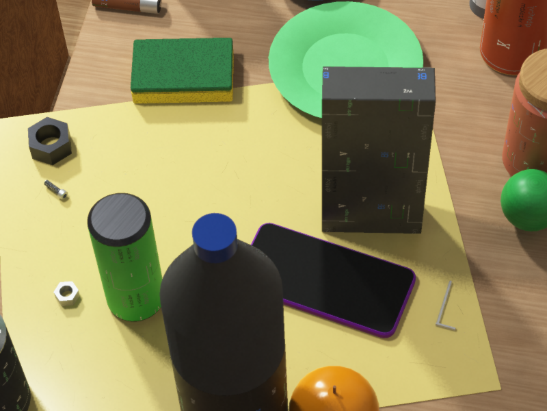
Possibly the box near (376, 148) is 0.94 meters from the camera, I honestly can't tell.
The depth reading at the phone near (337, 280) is 1.26 meters.
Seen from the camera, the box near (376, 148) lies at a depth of 1.19 meters.
